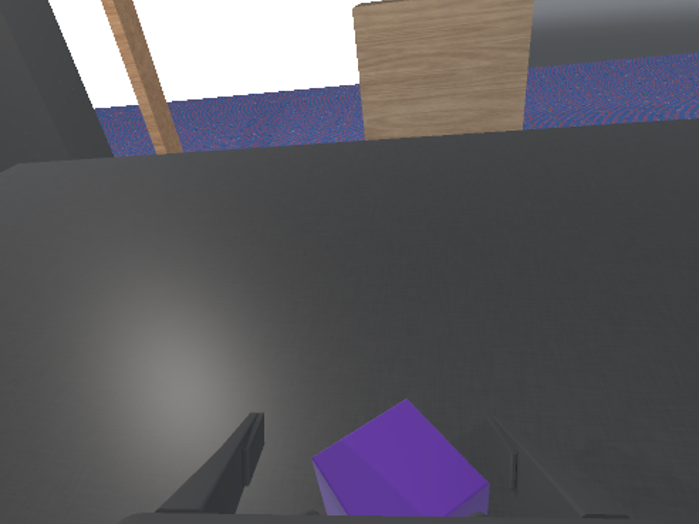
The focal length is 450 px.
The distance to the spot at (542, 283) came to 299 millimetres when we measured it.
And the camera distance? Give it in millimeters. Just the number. 299
